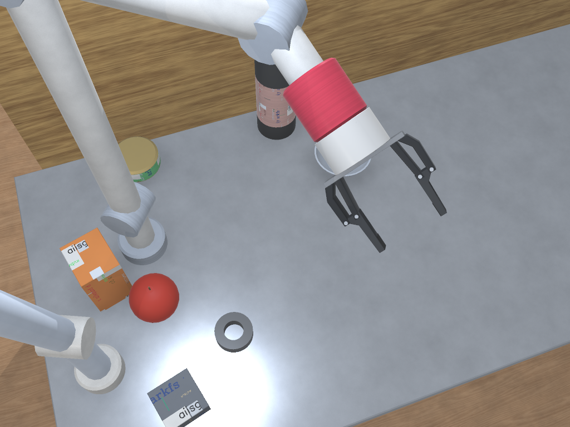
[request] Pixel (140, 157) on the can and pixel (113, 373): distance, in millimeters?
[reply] Looks like 395 millimeters.
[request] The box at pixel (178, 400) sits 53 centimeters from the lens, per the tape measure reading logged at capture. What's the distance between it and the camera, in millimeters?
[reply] It's 530 millimeters away.
